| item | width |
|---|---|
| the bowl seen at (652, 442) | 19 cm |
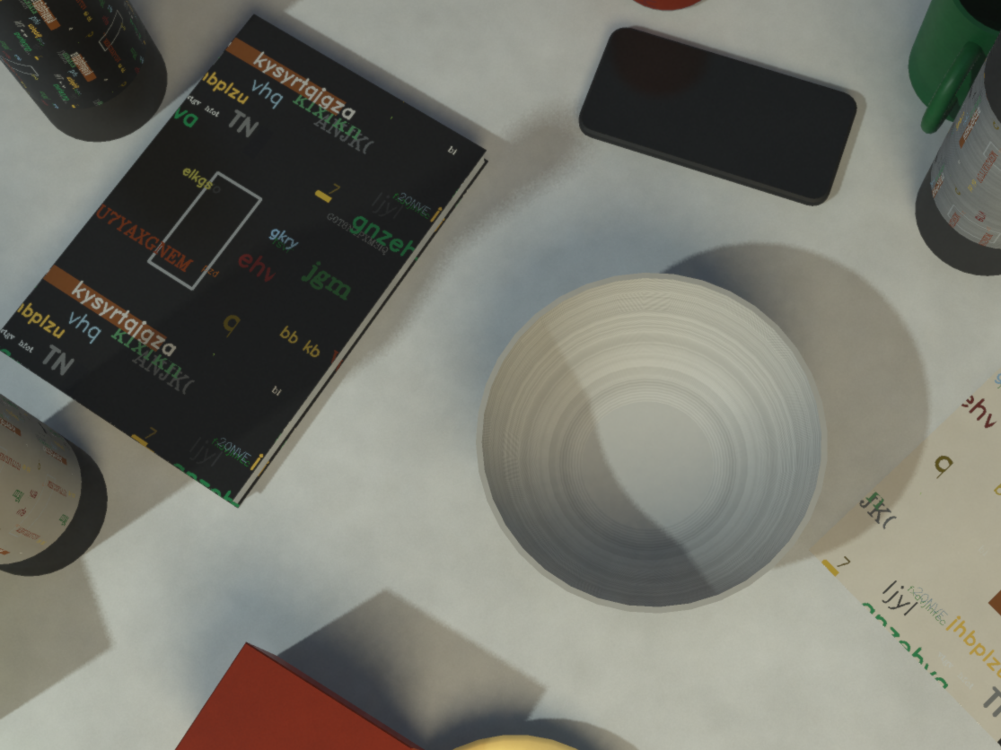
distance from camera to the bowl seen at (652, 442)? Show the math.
Real size = 19.0 cm, as given
Edges: (529, 320), (775, 565)
Size in the image = √((775 − 529)² + (565 − 320)²) = 347 px
Focal length ≈ 1400 px
Distance = focal length × real size / size in the image = 1400 × 19.0 / 347 = 76.7 cm
